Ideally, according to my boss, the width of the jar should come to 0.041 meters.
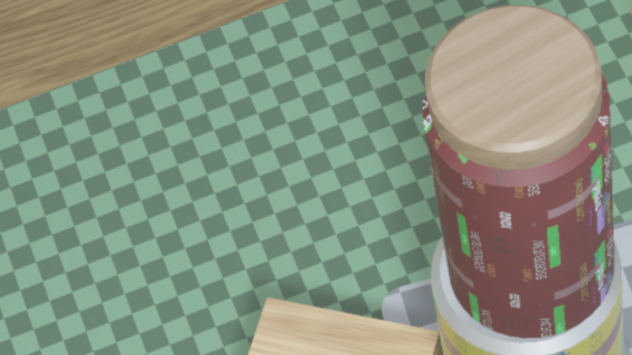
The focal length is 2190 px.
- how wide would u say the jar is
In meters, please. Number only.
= 0.062
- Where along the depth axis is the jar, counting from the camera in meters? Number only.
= 0.726
